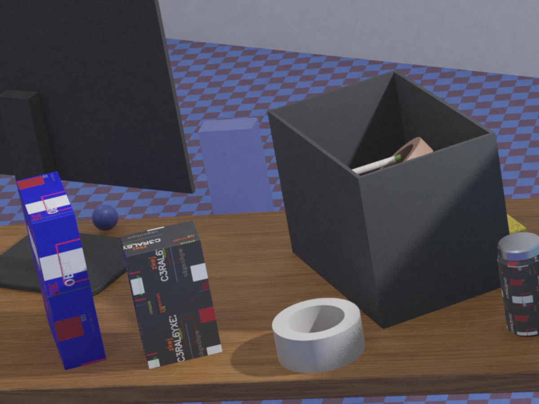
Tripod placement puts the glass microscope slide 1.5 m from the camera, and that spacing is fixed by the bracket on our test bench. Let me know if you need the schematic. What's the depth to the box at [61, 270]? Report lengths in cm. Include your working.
Real span ~ 26.4 cm
Endpoints: (40, 175), (83, 365)
Span in pixels = sqrt((83 - 40)**2 + (365 - 175)**2) = 195 px
Focal length ~ 2490 px
Depth = focal length * real span / span in pixels = 2490 * 26.4 / 195 = 337.1 cm
